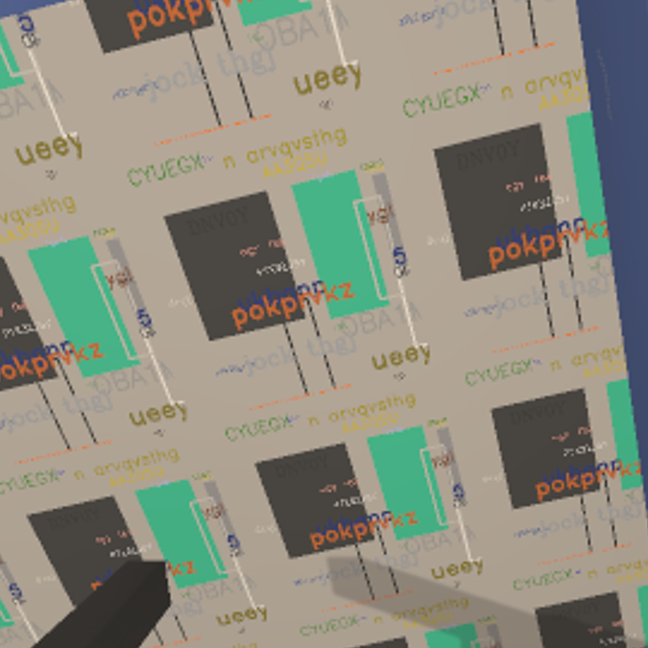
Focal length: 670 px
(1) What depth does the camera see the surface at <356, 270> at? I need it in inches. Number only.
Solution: 5.3
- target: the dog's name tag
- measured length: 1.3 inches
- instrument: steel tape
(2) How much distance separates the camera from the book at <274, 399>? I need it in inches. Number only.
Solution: 5.6
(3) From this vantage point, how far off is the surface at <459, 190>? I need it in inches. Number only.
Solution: 5.1
